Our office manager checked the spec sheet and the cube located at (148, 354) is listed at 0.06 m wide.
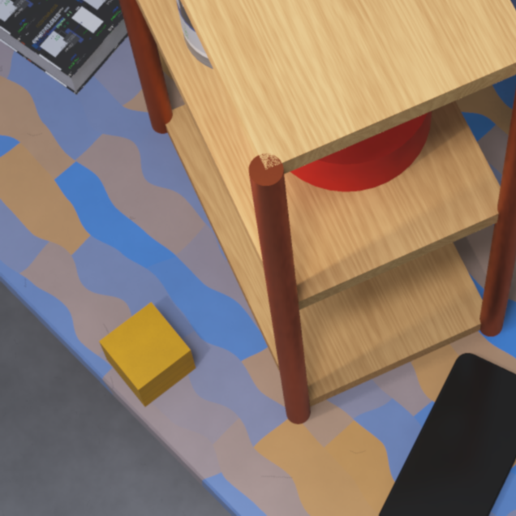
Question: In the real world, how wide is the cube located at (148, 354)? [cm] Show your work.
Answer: Physical size ~ 6.0 cm (given)
There's nothing to calculate: the width is 6.0 cm.
